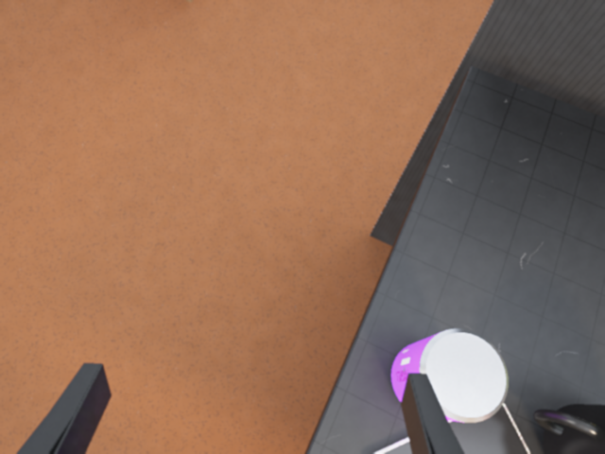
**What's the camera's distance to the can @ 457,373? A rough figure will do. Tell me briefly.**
Its depth is about 0.35m.

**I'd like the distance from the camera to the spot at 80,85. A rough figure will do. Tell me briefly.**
The depth is 1.66m.

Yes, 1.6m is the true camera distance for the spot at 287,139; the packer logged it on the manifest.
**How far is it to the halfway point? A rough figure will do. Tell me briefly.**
Going by the figure you gave, it's 0.8m.

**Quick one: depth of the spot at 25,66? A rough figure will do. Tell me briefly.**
The depth is 1.67m.

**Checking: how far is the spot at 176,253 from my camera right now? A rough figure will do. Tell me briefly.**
1.42m.

